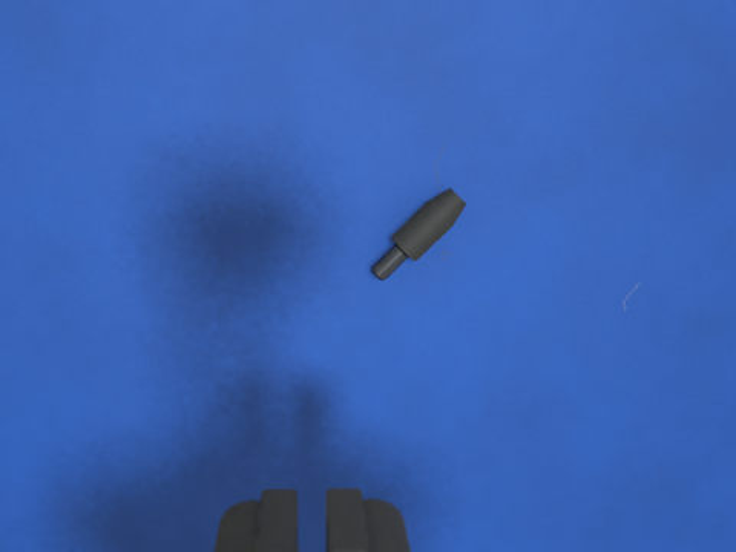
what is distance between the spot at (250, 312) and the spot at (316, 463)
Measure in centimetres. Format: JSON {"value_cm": 5.7}
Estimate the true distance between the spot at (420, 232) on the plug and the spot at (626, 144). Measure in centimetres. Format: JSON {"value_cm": 6.4}
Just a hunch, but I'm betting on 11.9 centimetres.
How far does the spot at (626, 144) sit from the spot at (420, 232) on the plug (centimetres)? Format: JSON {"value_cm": 6.4}
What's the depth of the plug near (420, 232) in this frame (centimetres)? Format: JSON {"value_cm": 18.4}
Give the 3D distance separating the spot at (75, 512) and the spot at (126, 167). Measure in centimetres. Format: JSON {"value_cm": 11.7}
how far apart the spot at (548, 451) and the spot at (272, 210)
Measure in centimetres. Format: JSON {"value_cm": 12.1}
